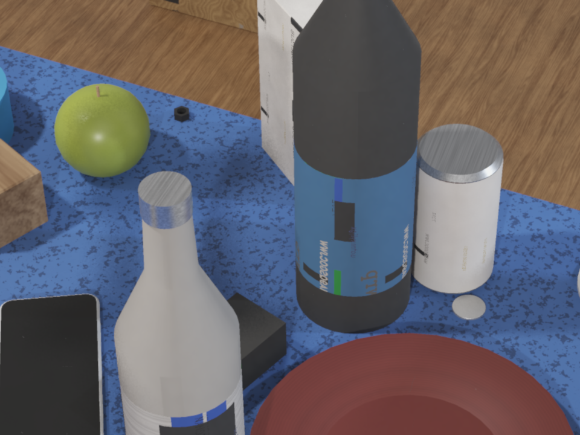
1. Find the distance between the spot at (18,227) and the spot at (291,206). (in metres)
About 0.22 metres, straight-line.
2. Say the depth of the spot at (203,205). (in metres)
Roughly 1.4 metres from the viewpoint.
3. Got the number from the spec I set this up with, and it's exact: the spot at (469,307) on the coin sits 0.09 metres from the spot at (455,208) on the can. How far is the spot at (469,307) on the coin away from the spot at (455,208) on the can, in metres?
0.09 metres, as you mentioned.
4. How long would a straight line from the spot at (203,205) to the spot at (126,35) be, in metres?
I get 1.53 metres.
